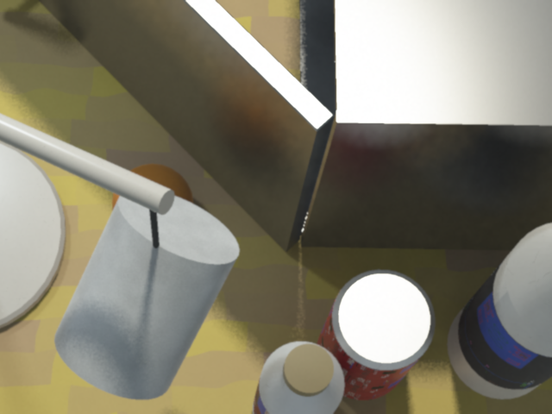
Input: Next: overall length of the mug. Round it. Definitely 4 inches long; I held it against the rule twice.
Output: 4 inches
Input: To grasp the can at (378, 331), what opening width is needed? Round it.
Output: 2 inches
